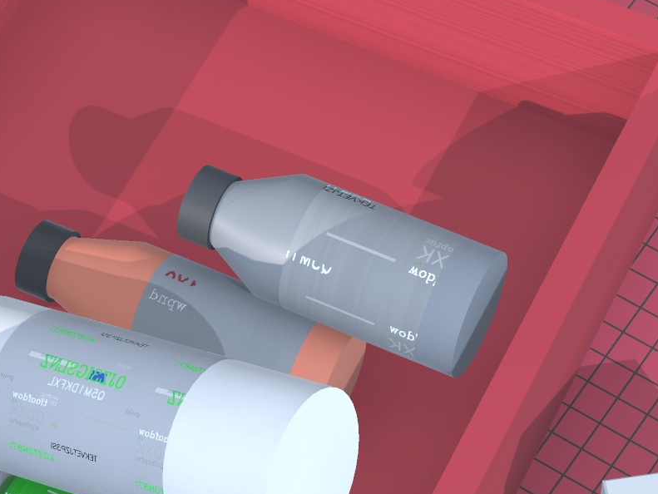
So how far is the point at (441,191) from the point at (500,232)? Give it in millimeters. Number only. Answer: 31
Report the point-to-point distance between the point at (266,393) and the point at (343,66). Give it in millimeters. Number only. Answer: 278
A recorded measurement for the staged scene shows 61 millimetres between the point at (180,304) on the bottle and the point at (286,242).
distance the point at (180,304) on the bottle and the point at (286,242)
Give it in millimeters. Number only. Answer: 61
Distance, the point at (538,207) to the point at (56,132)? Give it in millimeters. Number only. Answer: 223
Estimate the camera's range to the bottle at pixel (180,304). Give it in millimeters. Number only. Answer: 1080
